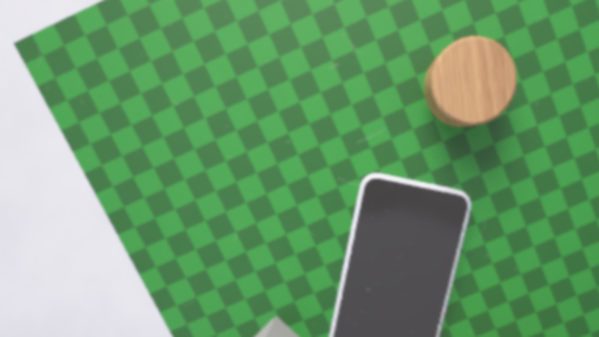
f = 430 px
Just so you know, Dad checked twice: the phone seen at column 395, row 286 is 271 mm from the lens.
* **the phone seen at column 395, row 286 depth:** 271 mm
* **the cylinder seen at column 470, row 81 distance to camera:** 233 mm
